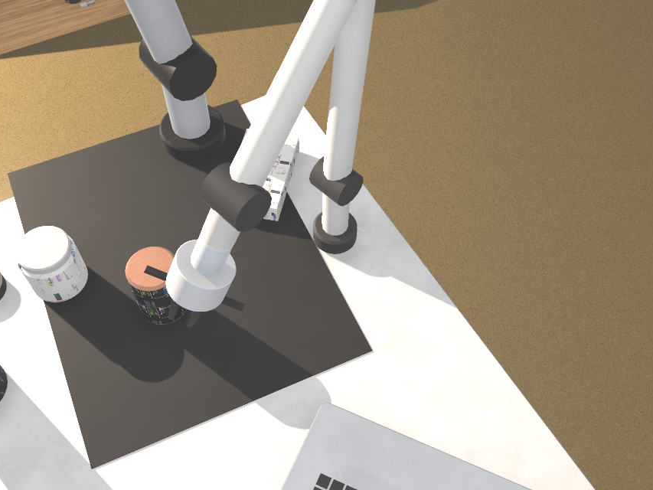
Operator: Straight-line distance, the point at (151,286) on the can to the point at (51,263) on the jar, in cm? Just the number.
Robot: 16
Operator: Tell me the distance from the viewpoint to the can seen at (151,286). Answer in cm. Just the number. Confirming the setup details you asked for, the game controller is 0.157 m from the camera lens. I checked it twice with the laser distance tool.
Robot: 103.6
